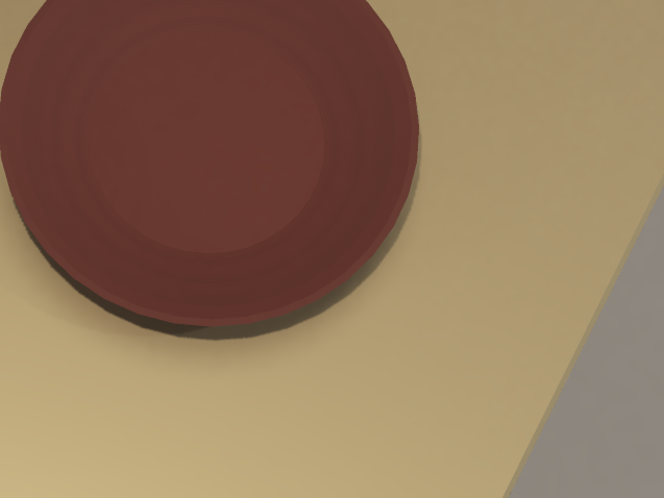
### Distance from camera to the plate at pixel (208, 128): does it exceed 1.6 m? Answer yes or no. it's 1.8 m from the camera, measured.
yes

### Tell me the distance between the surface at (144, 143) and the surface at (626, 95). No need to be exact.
about 0.2 m

